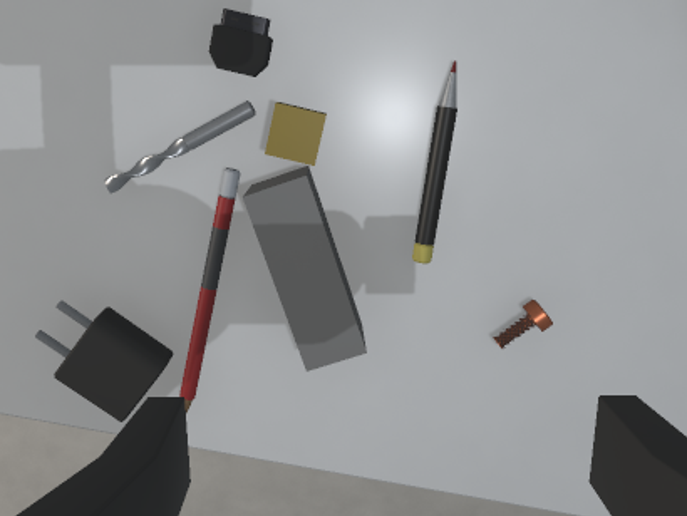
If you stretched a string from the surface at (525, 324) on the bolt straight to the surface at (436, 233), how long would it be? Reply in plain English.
Straight-line distance, the surface at (525, 324) on the bolt to the surface at (436, 233): 6.1 centimetres.

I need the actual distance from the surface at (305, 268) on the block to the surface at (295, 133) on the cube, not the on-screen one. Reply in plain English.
The distance from the surface at (305, 268) on the block to the surface at (295, 133) on the cube is 5.8 centimetres.

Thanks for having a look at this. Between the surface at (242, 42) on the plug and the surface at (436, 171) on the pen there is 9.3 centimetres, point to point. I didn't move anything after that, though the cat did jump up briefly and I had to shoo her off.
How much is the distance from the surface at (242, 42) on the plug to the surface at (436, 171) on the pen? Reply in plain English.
The vector from the surface at (242, 42) on the plug to the surface at (436, 171) on the pen has a length of 9.3 centimetres.

